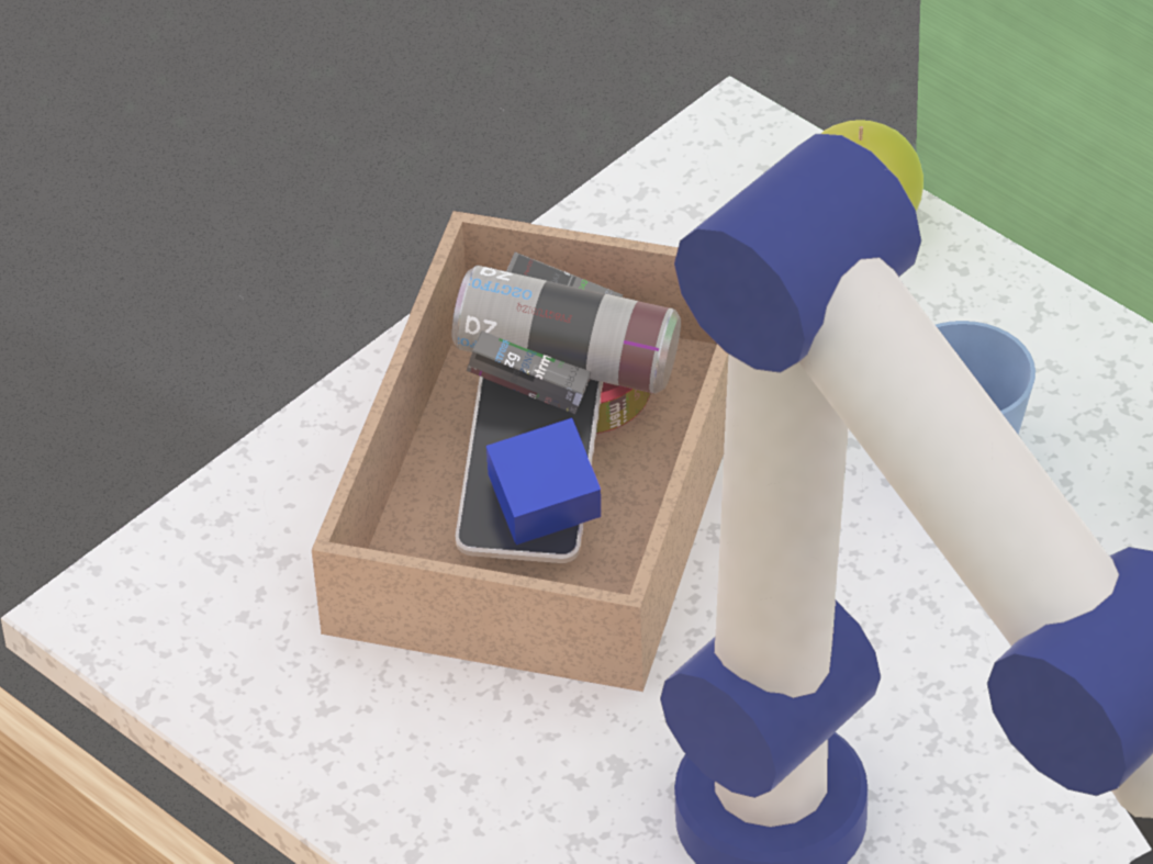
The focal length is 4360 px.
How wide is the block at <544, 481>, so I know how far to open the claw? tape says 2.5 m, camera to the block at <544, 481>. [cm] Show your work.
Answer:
Distance from the camera = 250.0 cm (from the question)
Opposite edges: (498, 496), (591, 465)
Size in pixels = sqrt((591 - 498)^2 + (496 - 465)^2) = 98 px
Actual size = distance from the camera * size in pixels / focal length = 250.0 * 98 / 4360 = 5.6 cm
